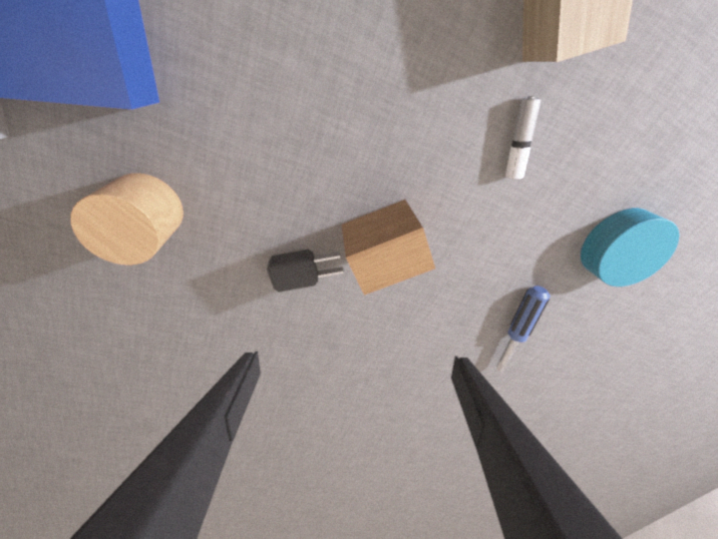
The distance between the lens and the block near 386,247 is 0.18 meters.
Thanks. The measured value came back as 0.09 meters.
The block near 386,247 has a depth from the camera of 0.09 meters.
